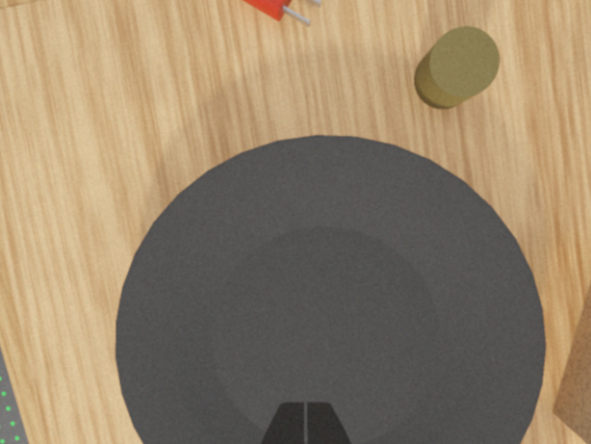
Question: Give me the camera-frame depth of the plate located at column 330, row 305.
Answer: 255 millimetres.

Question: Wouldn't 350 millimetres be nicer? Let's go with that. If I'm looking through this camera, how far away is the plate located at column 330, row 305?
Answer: 255 millimetres.

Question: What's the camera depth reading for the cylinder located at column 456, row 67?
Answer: 212 millimetres.

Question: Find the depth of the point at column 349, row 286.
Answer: 253 millimetres.

